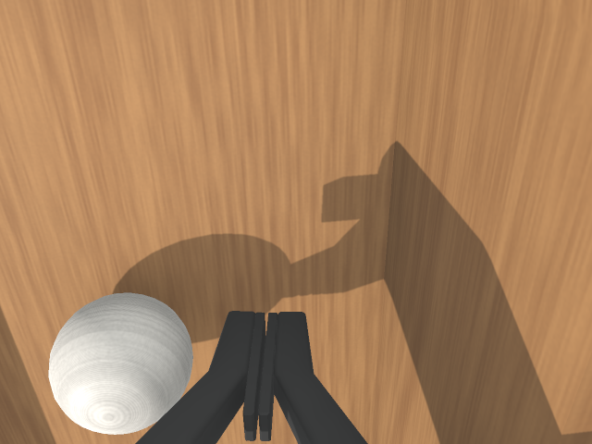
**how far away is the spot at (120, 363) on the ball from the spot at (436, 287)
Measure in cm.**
7 centimetres

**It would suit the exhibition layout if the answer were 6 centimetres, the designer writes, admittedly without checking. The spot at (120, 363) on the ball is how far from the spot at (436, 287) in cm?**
7 centimetres

